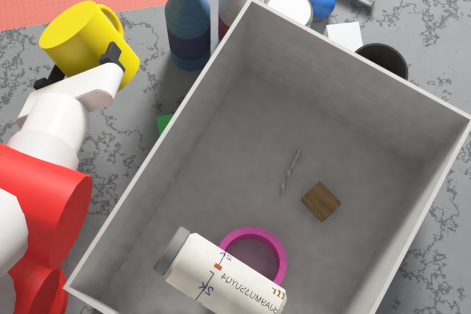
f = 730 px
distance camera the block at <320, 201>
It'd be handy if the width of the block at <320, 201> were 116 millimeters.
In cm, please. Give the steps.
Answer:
True size ≈ 4.4 cm
Opposite edges: (309, 190), (331, 213)
Apparent size = √((331 − 309)² + (213 − 190)²) = 32 px
Depth = focal length × true size ÷ apparent size = 730 × 4.4 ÷ 32 = 100.4 cm
